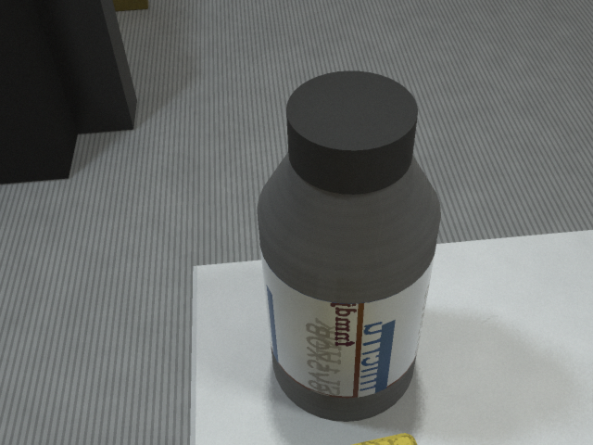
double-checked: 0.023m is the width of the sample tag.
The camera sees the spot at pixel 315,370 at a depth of 0.194m.
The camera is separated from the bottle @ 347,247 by 0.158m.
